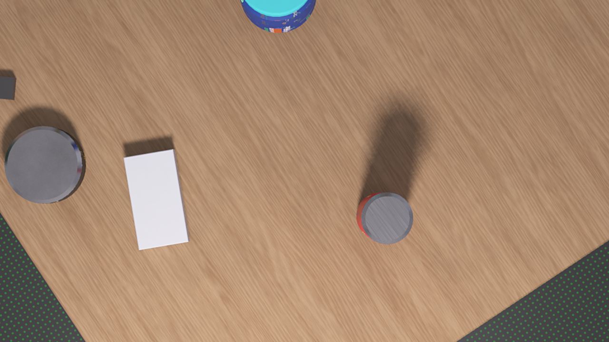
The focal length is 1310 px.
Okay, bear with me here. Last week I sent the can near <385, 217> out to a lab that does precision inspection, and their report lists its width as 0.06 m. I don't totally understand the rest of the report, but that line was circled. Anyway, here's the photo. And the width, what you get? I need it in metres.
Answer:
0.06 m wide.
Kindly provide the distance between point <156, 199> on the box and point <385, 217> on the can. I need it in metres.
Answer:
0.26 m
